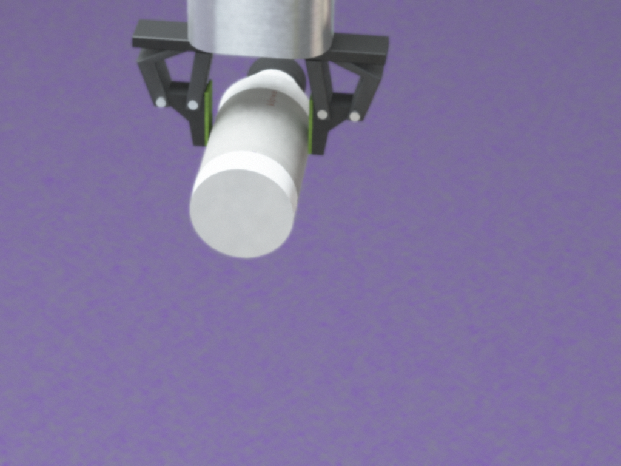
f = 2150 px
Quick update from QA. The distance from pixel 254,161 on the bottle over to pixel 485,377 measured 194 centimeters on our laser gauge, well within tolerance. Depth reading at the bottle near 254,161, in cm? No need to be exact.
111
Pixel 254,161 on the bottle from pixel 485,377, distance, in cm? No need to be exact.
194
